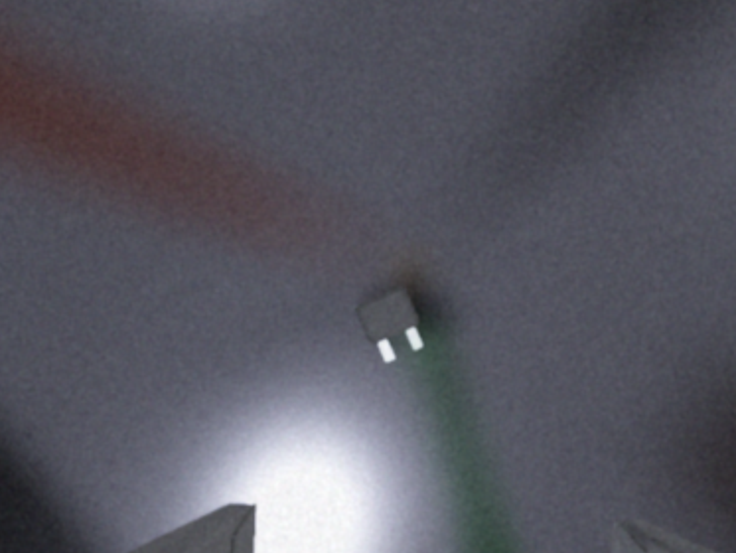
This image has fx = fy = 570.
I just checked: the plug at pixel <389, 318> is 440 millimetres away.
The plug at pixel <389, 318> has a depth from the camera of 440 millimetres.
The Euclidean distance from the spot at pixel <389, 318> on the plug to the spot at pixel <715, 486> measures 307 millimetres.
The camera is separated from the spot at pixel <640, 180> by 448 millimetres.
